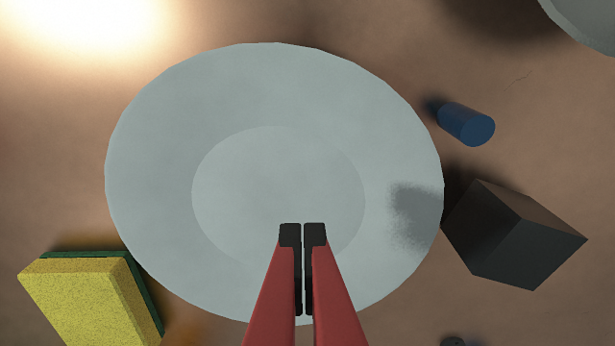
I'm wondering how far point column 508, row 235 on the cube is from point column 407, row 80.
Roughly 10.4 cm
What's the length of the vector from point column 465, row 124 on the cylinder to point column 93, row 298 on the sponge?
Roughly 27.9 cm
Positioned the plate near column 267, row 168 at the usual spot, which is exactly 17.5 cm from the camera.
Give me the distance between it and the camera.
17.5 cm
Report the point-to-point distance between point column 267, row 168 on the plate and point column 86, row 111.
Roughly 11.4 cm
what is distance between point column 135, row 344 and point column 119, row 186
Roughly 15.7 cm
